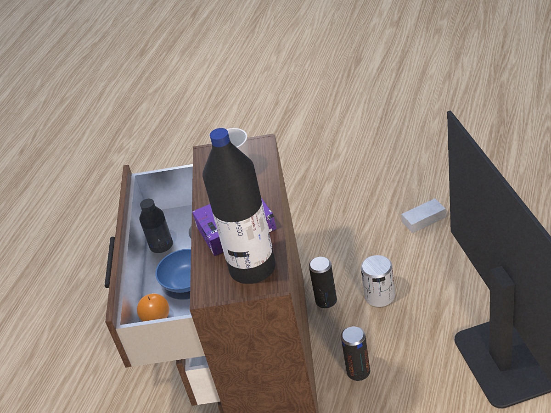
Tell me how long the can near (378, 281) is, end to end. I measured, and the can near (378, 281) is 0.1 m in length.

0.1 m.

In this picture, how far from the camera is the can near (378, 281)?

1.59 m from the camera.

